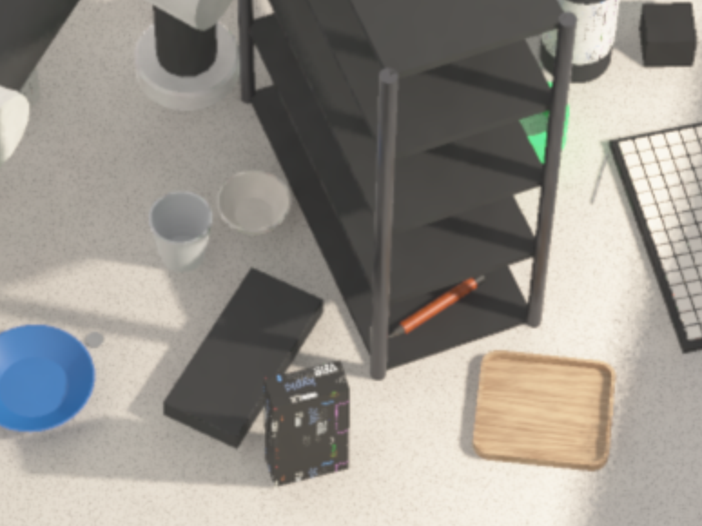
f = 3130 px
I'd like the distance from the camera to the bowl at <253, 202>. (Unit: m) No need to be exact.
3.7 m.

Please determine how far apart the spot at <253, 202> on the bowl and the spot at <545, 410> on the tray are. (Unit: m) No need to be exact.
0.4 m.

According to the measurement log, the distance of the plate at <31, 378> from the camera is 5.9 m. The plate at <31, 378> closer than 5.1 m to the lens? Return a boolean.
False

